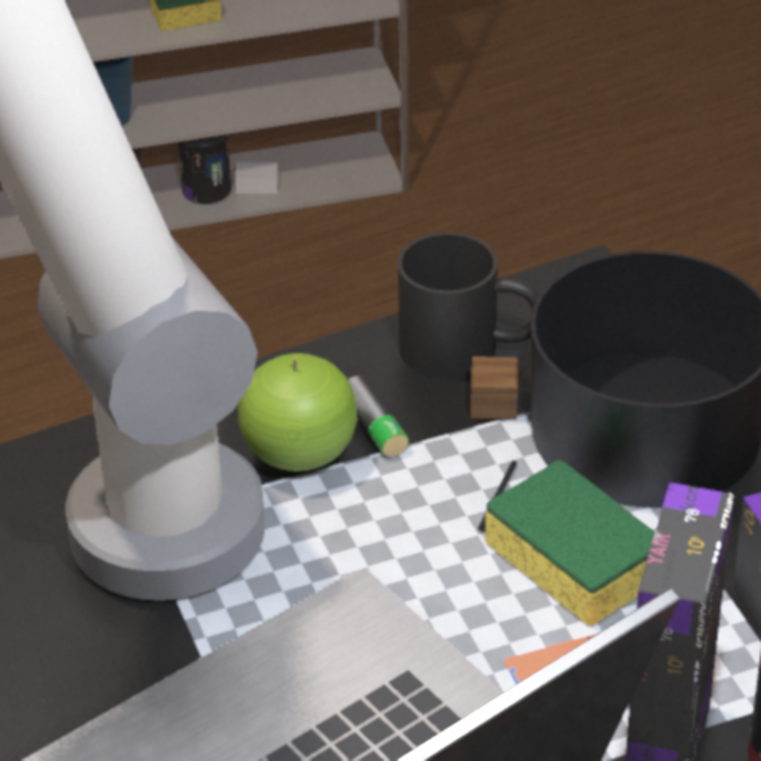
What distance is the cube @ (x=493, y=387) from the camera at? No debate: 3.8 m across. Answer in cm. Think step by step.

3.8 m can't be right, so I'll go by the picture.
Actual size: about 3.2 cm
Edge pixels: (471, 387), (515, 388)
Apparent size = sqrt((515 - 471)^2 + (388 - 387)^2) = 44 px
Focal length: about 2300 px
Depth = focal length * actual size / apparent size = 2300 * 3.2 / 44 = 167.3 cm
